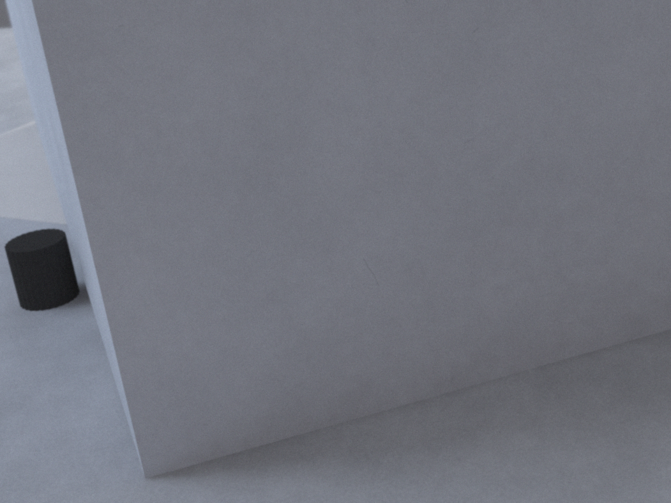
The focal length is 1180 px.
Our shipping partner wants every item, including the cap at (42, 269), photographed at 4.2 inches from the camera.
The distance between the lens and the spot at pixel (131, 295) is 11 inches.
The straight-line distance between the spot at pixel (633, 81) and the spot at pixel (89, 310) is 7.8 inches.
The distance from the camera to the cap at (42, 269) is 15.8 inches.
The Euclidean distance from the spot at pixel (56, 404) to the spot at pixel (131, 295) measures 3 inches.
